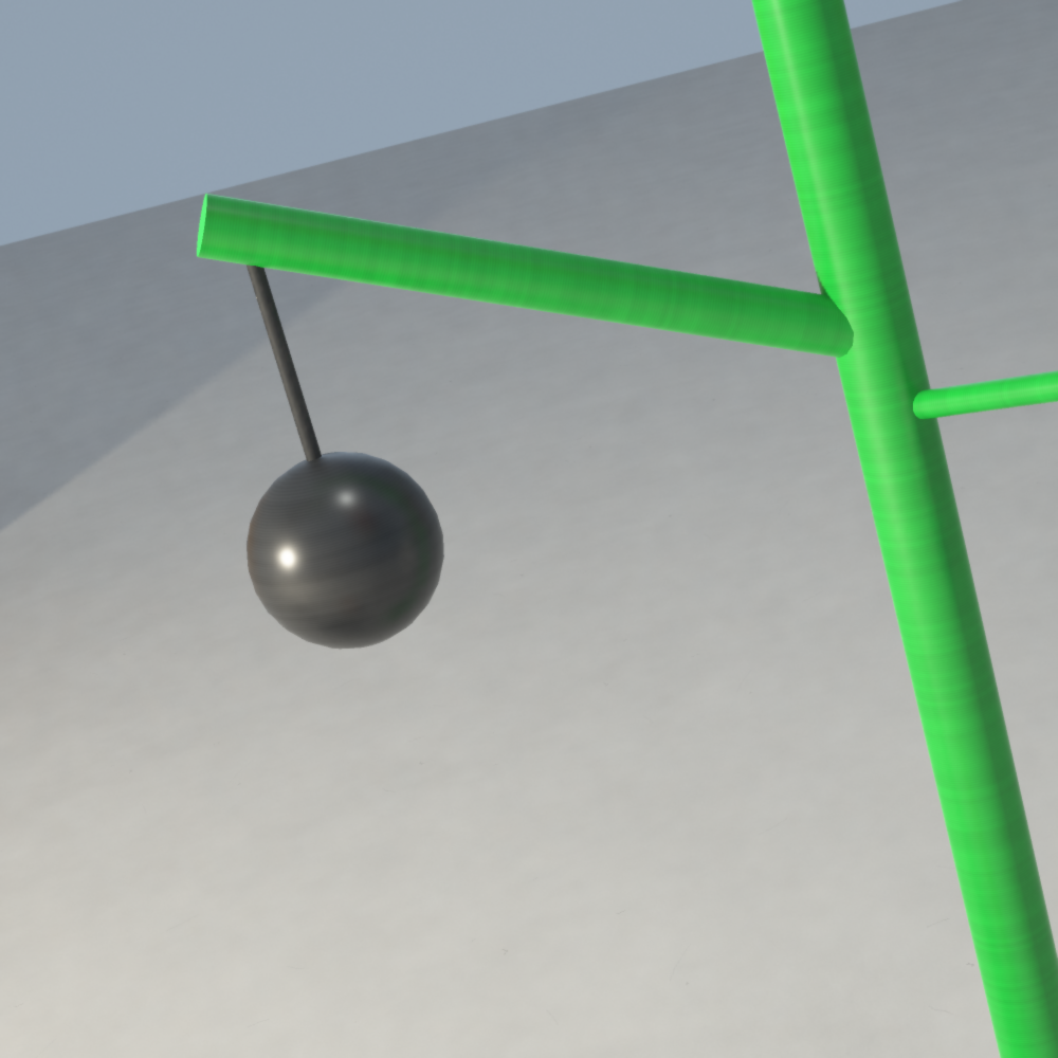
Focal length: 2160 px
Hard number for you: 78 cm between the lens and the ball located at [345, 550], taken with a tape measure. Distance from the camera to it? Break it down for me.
Distance from the camera = 78.0 cm (from the question)
No estimate is needed, so the answer is 78.0 cm.
